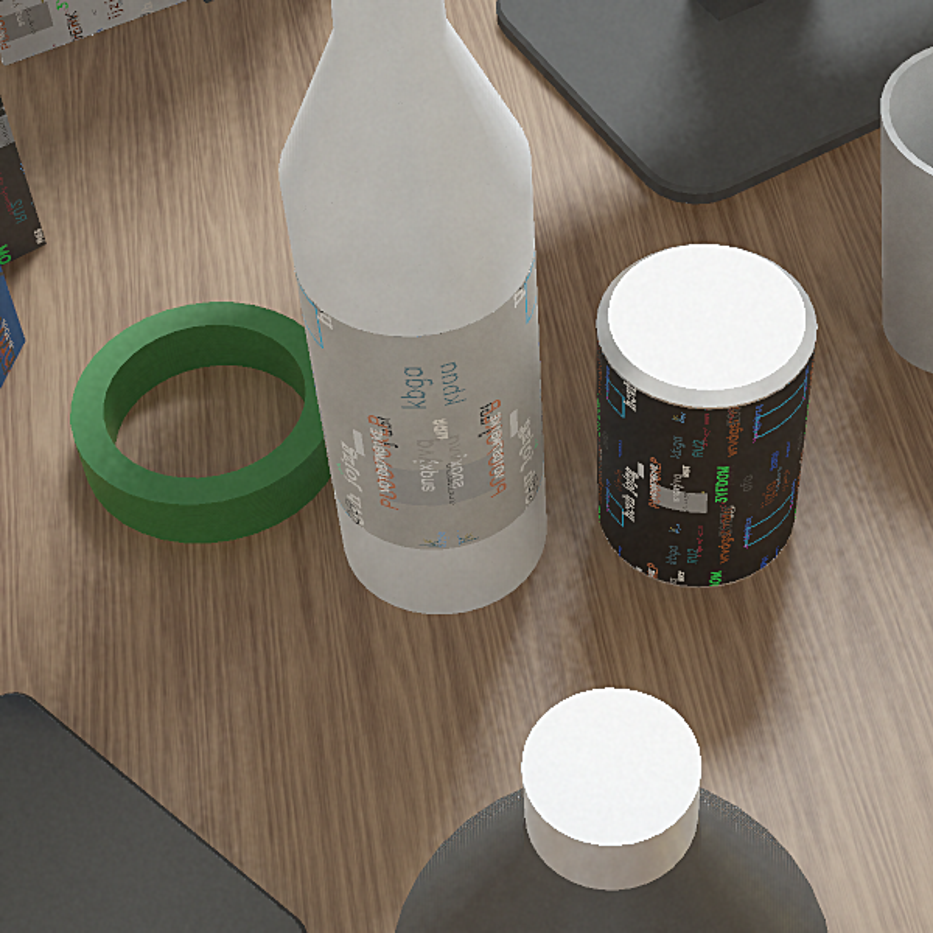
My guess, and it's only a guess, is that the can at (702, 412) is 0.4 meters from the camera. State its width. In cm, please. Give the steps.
Depth ≈ 68.7 cm
Edges: (597, 415), (806, 415)
Size in the image = 806 - 597 = 209 px
Focal length ≈ 2010 px
Real size = depth * size in the image / focal length = 68.7 * 209 / 2010 = 7.1 cm
